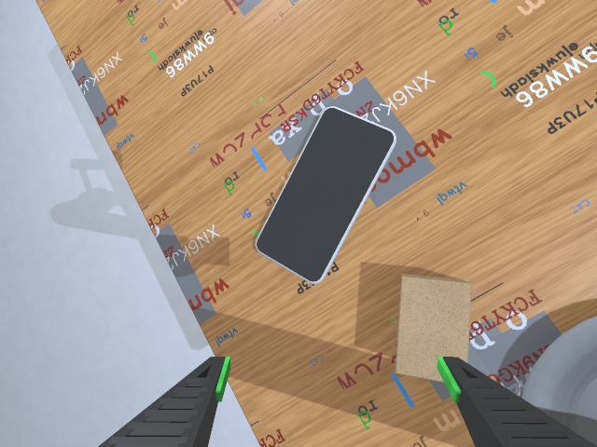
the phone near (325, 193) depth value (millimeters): 304
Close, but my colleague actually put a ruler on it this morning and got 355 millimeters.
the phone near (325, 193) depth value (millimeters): 355
